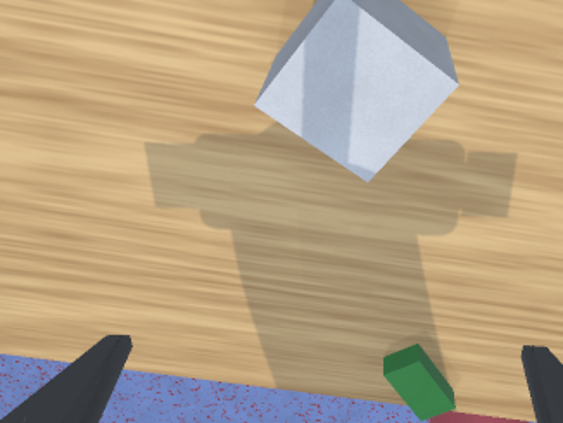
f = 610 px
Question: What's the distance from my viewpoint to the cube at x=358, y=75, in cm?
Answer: 17.8 cm

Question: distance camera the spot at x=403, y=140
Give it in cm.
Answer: 18.8 cm

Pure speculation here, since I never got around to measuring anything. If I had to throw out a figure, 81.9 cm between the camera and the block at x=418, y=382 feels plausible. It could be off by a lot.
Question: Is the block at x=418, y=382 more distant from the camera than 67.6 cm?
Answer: no

